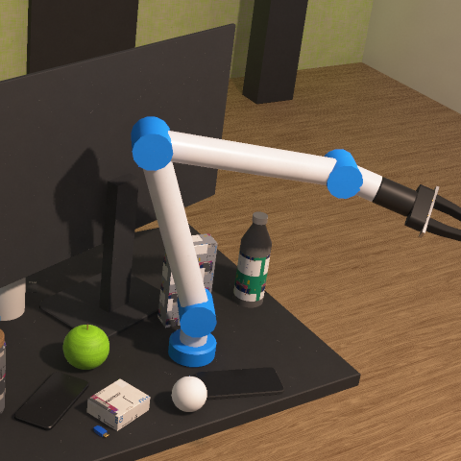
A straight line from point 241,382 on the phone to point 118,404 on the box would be 0.24 m long.
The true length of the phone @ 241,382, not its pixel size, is 0.14 m.
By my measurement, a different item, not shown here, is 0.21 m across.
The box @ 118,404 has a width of 0.08 m.
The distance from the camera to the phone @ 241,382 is 1.84 m.
